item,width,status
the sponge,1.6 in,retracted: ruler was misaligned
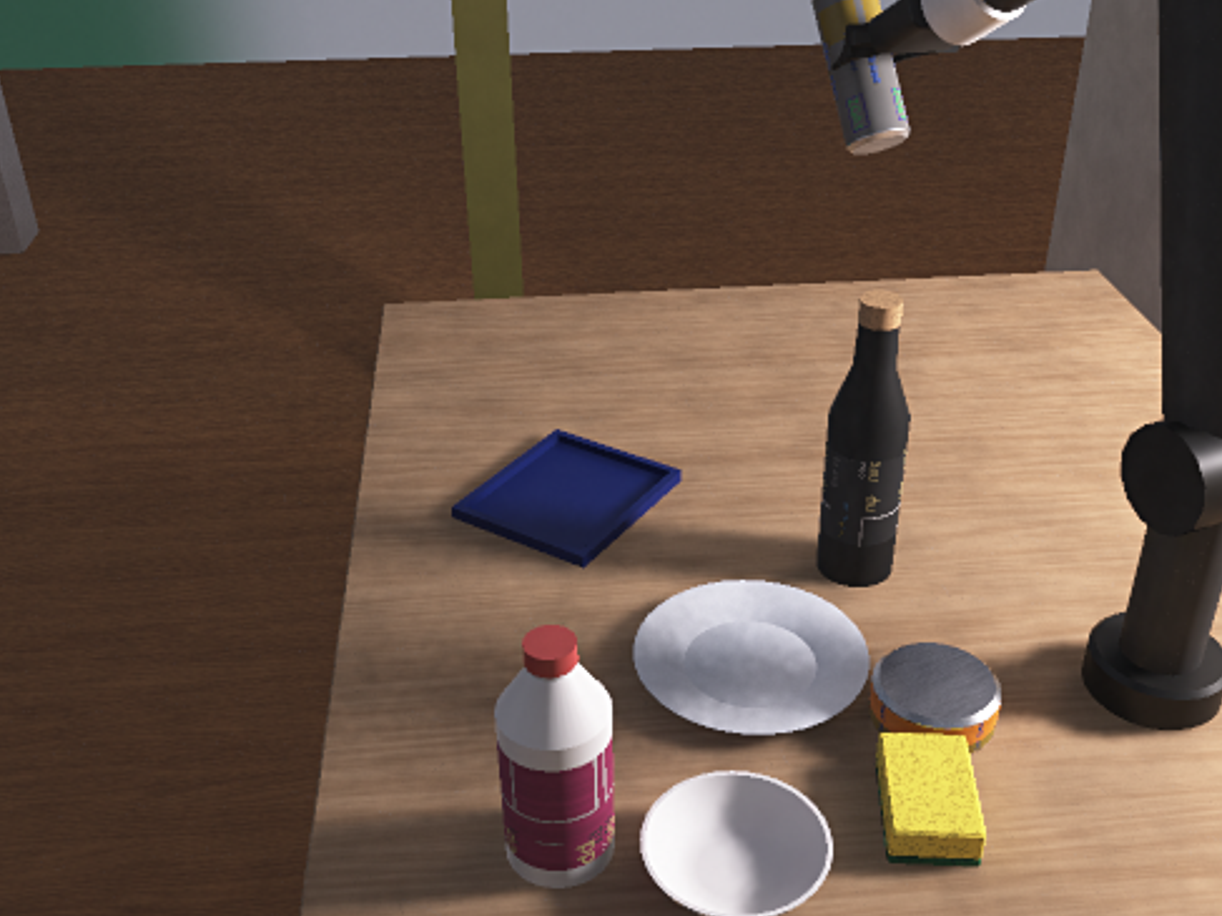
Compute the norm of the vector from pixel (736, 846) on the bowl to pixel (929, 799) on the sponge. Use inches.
around 4.8 in
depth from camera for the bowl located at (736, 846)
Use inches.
around 31.4 in
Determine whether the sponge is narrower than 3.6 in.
yes
